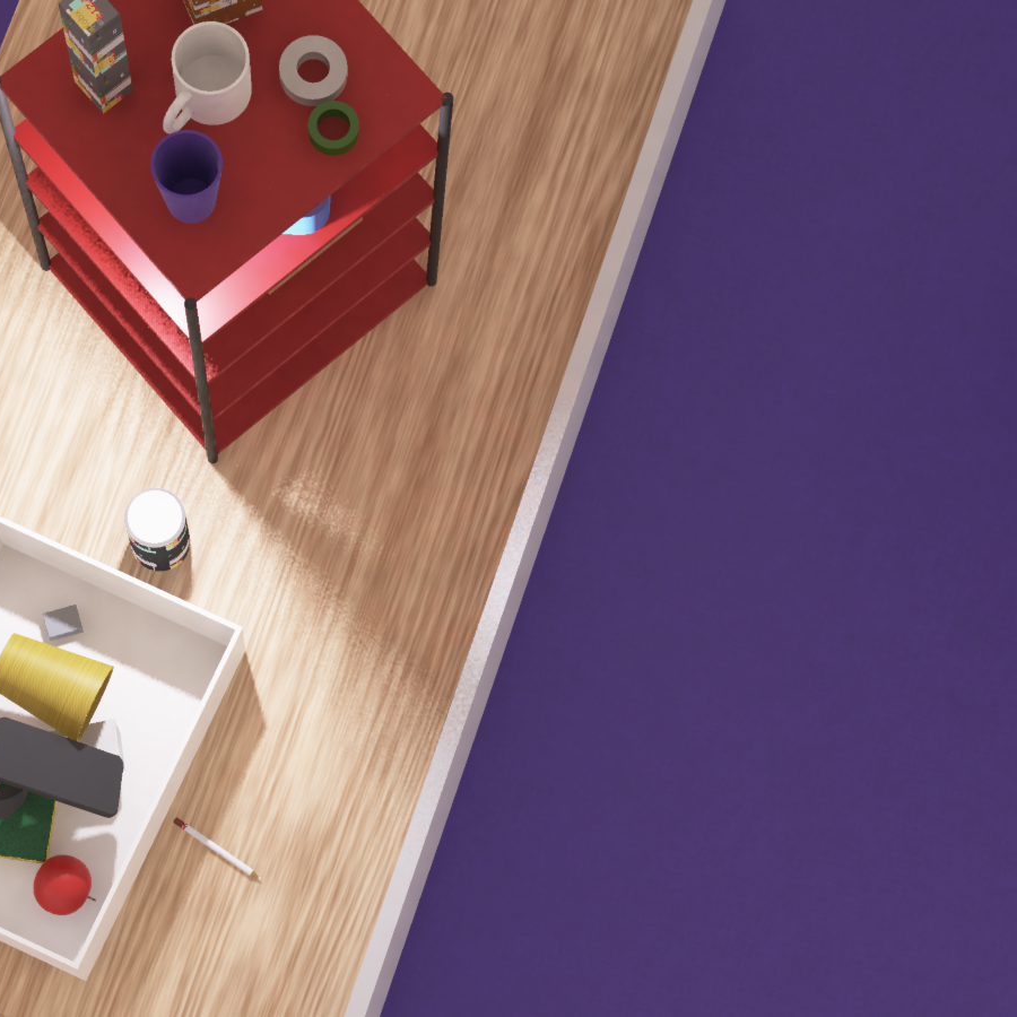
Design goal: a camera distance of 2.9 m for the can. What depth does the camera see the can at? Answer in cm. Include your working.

Actual span: about 6.4 cm
Edge pixels: (128, 535), (187, 523)
Span in pixels = sqrt((187 - 128)^2 + (535 - 523)^2) = 60 px
Focal length: about 3280 px
Depth = focal length * actual span / span in pixels = 3280 * 6.4 / 60 = 349.9 cm
